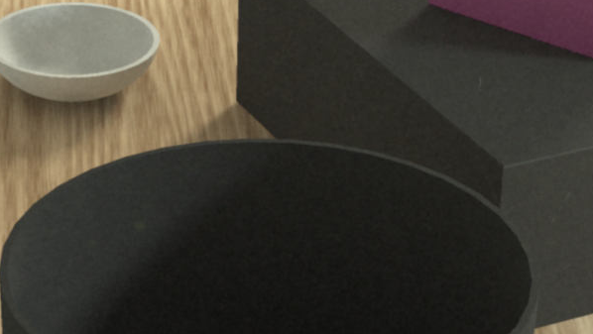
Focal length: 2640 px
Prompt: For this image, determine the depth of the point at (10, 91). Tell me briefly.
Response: Around 135.1 cm.

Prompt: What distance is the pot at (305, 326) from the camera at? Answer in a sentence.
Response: The camera is 110 cm from the pot at (305, 326).

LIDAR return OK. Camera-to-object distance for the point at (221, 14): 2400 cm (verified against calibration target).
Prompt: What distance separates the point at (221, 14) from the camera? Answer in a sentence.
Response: About 144.1 cm, going by the photo. Is 2400 cm a typo?

